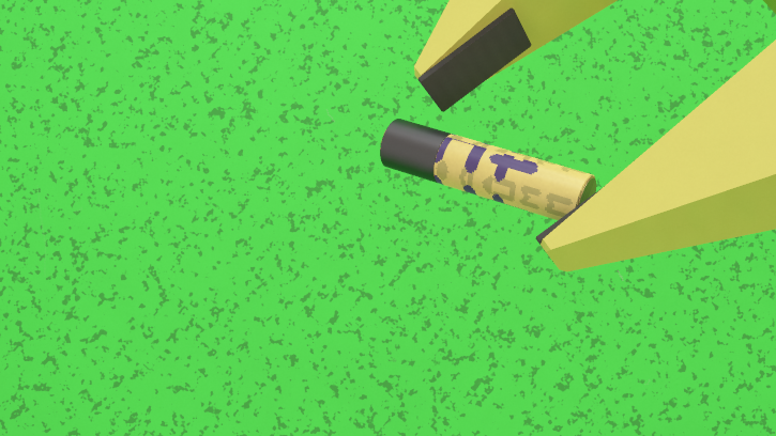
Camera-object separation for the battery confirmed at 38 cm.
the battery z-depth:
38 cm
